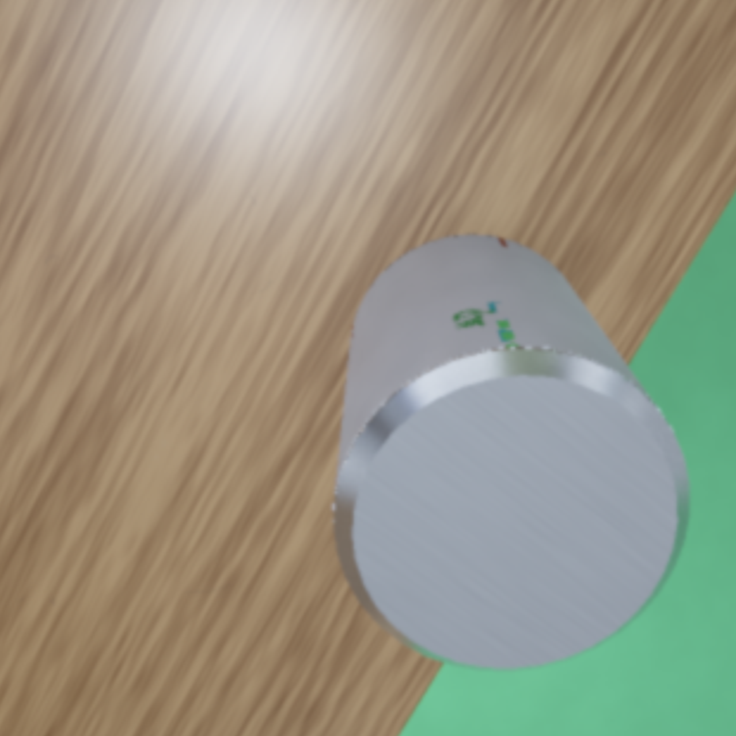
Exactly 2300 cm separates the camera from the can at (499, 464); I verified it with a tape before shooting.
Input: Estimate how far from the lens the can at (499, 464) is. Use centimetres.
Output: 2300 cm can't be right. It looks like about 18.3 cm.
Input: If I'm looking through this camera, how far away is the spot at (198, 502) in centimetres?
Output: 31.1 cm.
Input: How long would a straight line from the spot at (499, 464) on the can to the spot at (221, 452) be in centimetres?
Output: 14.2 cm.
